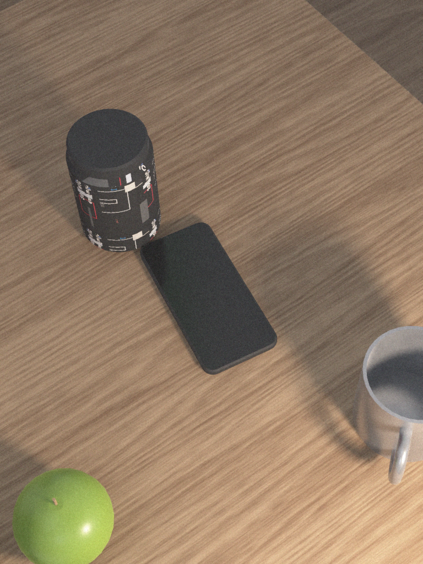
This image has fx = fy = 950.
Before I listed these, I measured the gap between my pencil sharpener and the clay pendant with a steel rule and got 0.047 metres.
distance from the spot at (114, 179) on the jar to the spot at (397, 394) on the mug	0.315 metres
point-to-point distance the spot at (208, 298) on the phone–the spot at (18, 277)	0.188 metres
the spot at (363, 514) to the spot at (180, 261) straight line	0.295 metres
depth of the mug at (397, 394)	0.843 metres
